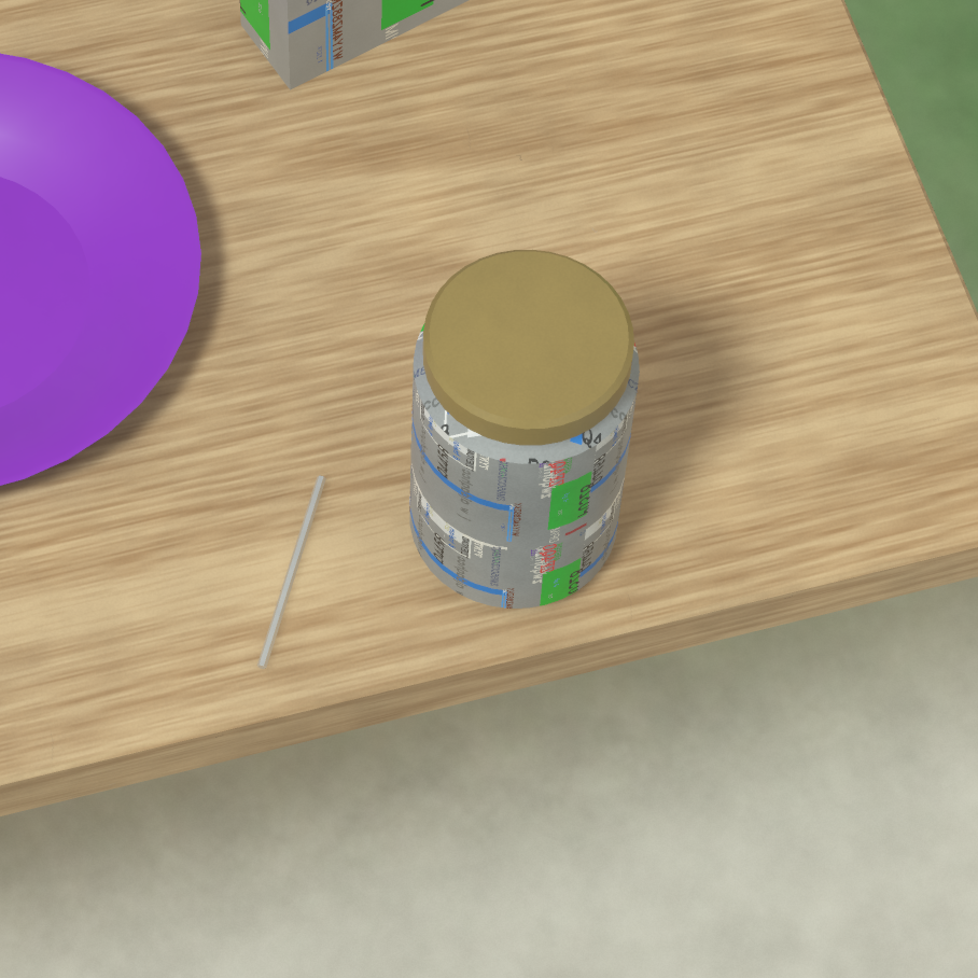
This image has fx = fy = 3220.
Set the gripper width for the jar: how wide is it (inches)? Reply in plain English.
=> Something like 3 inches.
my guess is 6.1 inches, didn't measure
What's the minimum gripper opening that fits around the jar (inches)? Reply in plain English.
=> Something like 3 inches.
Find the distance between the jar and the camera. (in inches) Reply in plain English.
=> Estimated at 41.9 inches.
